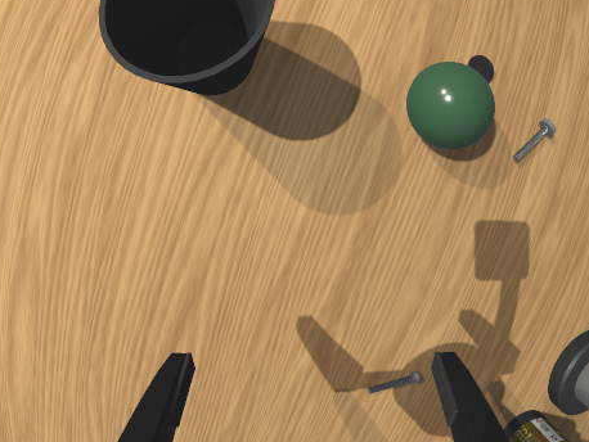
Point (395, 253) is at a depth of 10.5in.
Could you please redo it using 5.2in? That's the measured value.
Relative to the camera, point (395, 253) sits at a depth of 5.2in.
